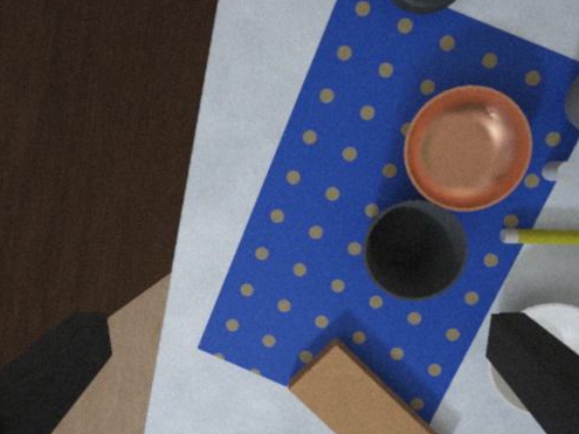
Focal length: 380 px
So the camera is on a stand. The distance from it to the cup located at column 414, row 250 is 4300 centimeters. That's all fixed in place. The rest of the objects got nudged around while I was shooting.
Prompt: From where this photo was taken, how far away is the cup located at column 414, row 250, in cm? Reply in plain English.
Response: 4300 centimeters can't be right. It looks like about 40.4 centimeters.

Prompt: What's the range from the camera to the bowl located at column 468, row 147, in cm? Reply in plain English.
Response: I'd estimate 38.5 centimeters.

